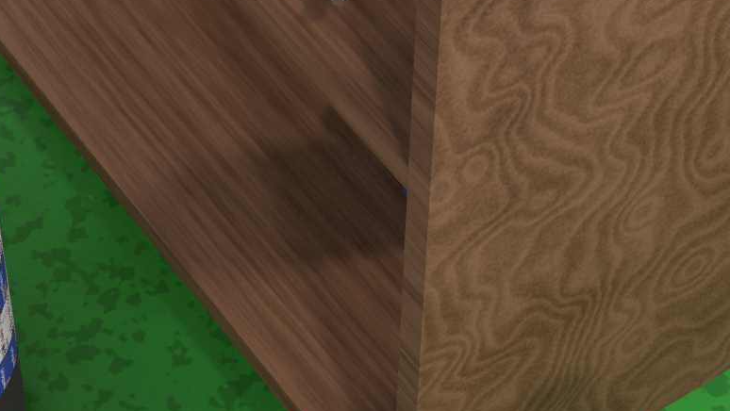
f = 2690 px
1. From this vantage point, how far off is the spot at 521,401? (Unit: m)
1.106 metres
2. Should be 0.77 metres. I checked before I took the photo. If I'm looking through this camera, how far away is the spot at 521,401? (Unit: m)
0.77 metres
